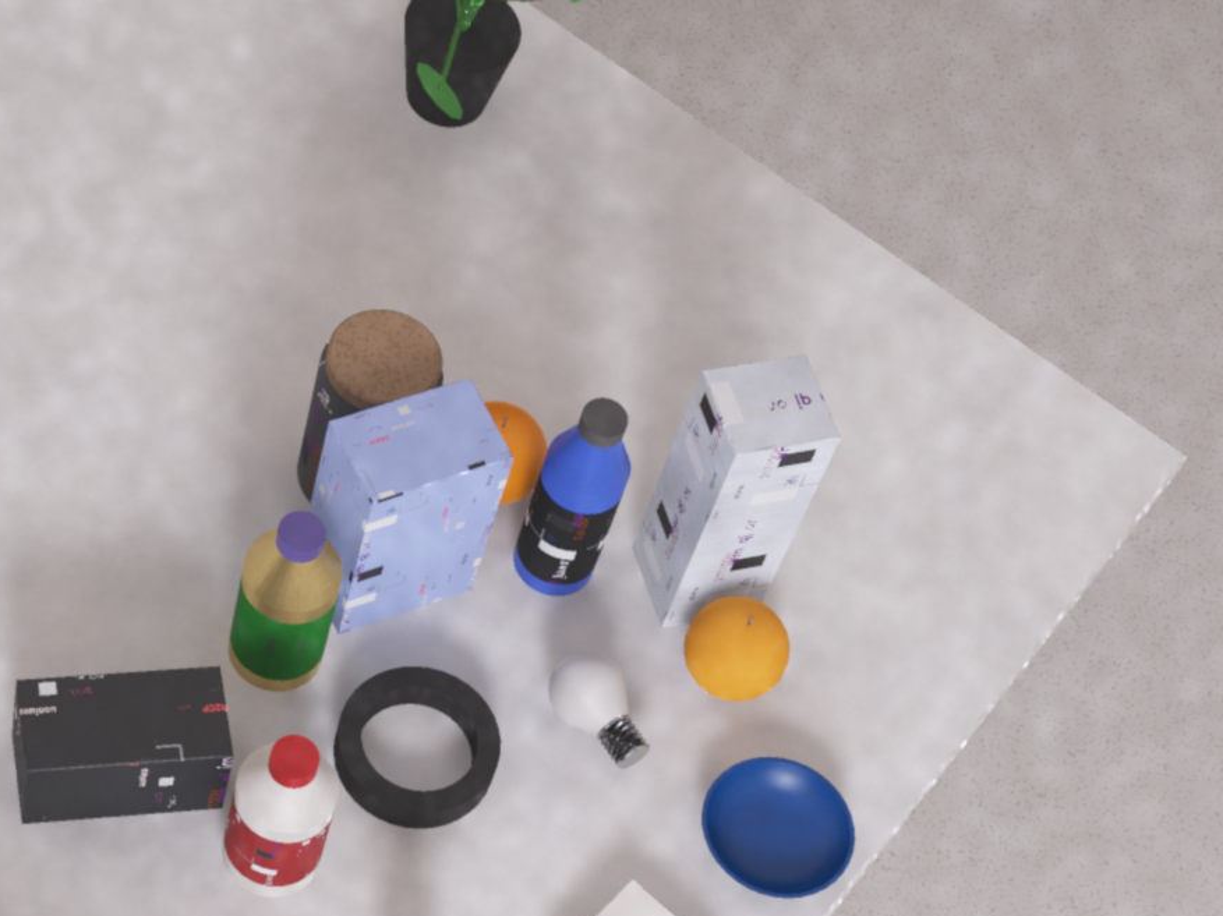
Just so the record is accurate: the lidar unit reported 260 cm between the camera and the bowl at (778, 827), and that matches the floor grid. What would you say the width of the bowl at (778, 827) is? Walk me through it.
Distance ≈ 260.0 cm, as given
Edges: (723, 772), (833, 883)
Span in the image = √((833 − 723)² + (883 − 772)²) = 156 px
Focal length ≈ 3150 px
True span = distance × span in the image ÷ focal length = 260.0 × 156 ÷ 3150 = 12.9 cm
